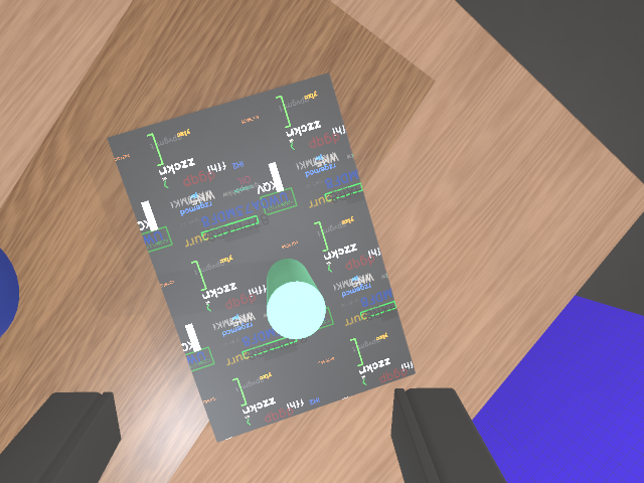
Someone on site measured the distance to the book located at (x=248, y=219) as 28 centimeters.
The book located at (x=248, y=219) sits 28 centimeters from the camera.
